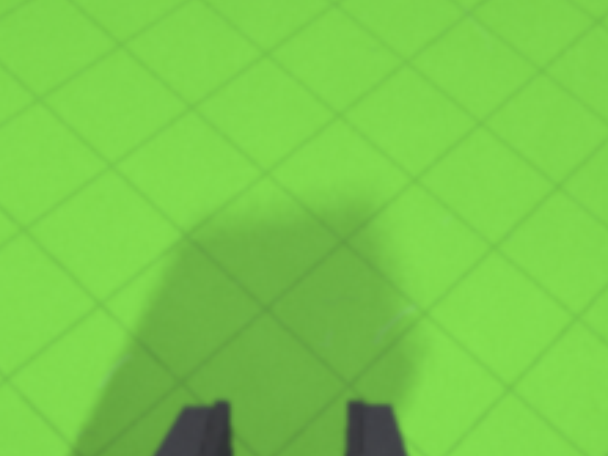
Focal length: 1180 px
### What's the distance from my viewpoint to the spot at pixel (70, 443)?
23.1 centimetres.

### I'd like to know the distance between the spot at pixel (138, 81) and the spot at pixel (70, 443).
8.9 centimetres.

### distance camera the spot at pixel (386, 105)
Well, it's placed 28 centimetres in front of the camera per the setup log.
28 centimetres.

